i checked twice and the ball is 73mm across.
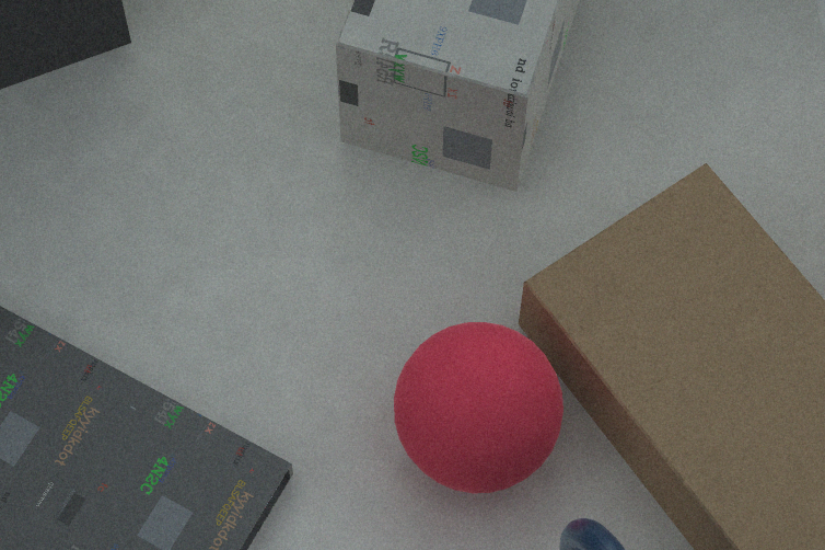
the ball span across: 73mm.
